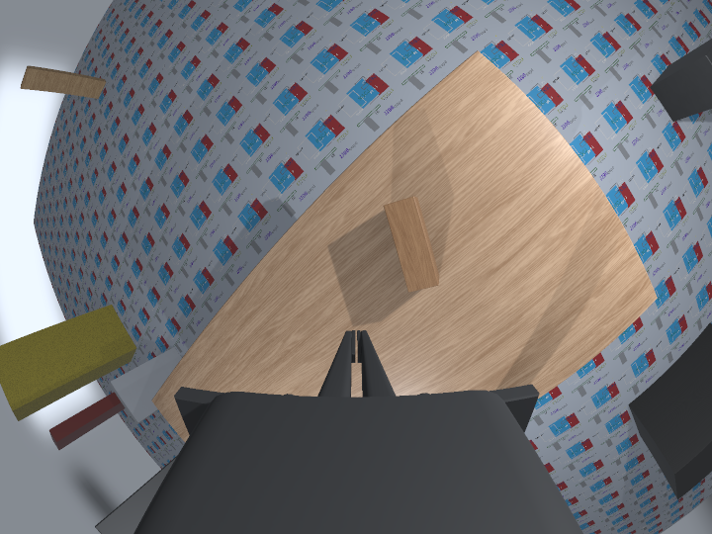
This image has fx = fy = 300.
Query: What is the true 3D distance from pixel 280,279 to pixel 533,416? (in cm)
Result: 158.1
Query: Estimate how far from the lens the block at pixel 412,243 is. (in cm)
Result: 40.9
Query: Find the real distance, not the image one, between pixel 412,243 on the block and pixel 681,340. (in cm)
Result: 196.2
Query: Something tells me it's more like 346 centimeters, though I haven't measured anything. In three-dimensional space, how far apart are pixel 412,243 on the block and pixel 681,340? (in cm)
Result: 196.2
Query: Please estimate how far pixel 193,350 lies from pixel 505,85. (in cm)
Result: 89.3
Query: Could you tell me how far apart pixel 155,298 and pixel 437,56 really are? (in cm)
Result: 245.2
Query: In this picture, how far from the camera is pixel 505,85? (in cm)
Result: 37.5
